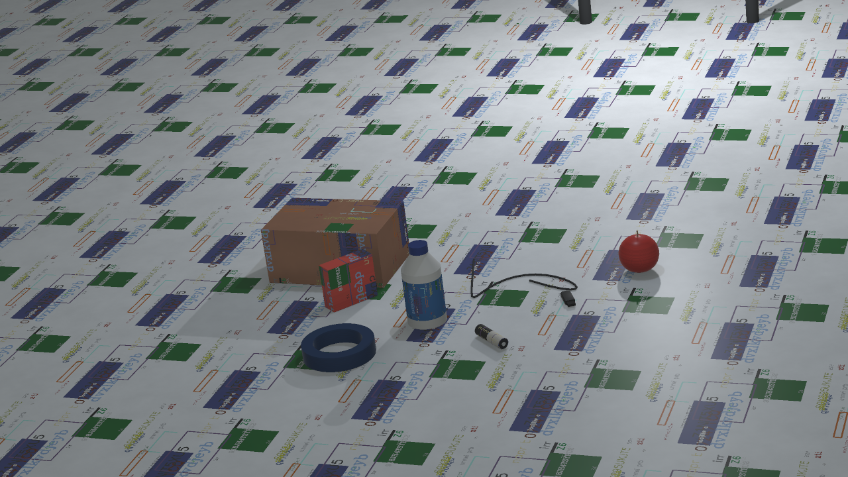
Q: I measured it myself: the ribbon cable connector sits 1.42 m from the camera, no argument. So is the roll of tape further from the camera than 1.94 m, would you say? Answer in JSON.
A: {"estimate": true}
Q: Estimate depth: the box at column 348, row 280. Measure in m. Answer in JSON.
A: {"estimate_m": 2.86}
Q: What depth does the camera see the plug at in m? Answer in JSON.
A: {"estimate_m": 2.8}
